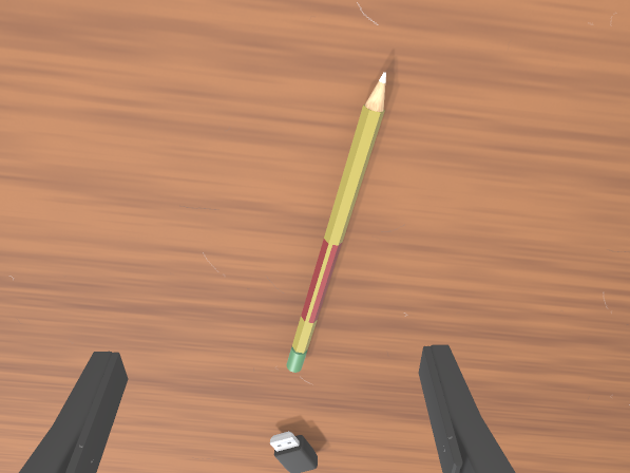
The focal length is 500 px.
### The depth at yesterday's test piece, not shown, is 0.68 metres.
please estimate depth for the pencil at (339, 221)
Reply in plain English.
Estimated at 0.196 metres.

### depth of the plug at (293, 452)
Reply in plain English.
Its depth is about 0.279 metres.

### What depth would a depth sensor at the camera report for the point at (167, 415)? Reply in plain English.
About 0.278 metres.

